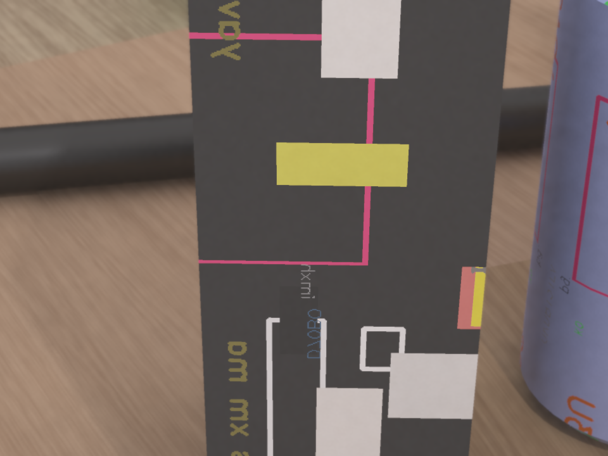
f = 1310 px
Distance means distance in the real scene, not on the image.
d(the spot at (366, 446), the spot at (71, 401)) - 12.3cm
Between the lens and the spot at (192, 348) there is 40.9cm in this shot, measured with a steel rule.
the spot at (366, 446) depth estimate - 29.6cm
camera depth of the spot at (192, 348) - 40.9cm
